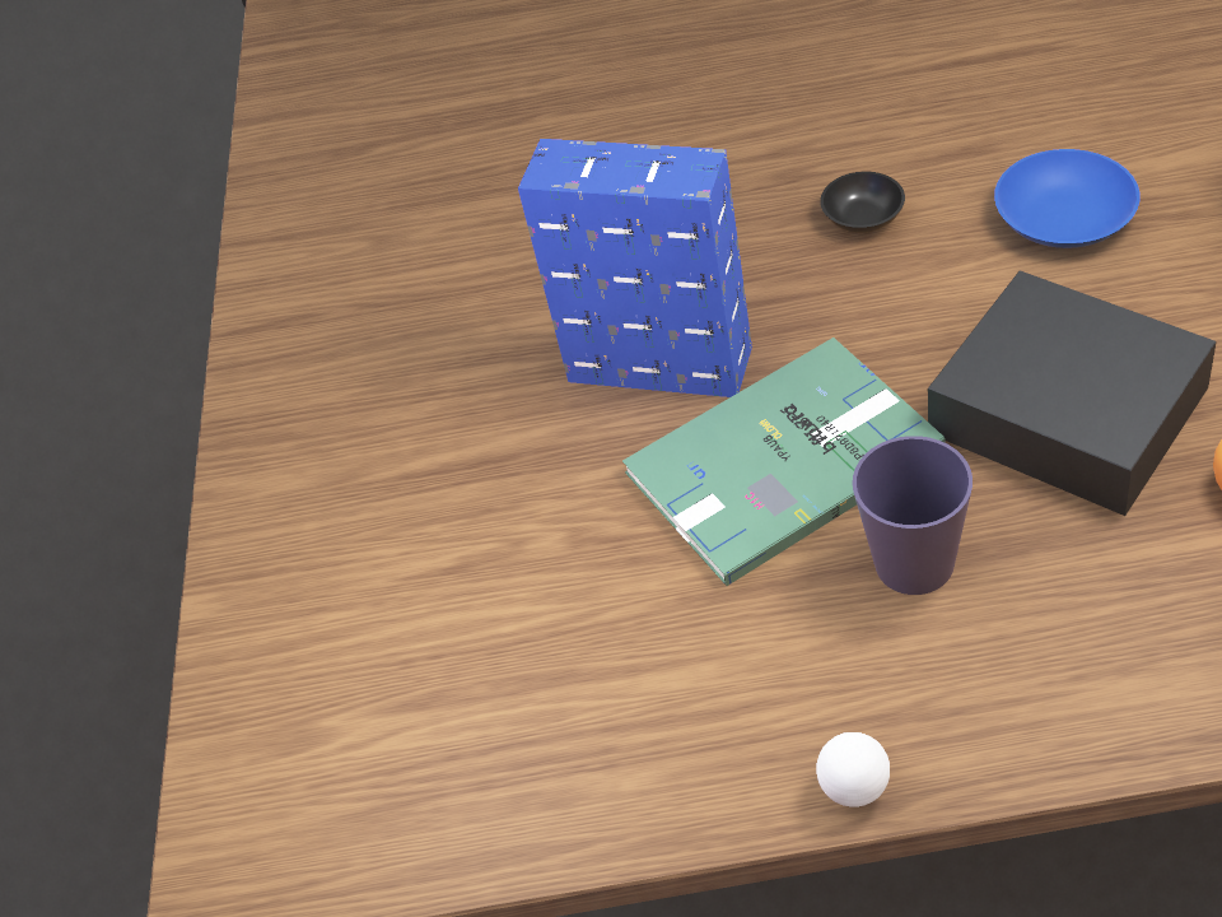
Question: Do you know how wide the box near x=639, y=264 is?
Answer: ~0.16 m

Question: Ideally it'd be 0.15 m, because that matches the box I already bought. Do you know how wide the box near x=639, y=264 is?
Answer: ~0.16 m

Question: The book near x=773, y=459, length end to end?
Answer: ~0.22 m

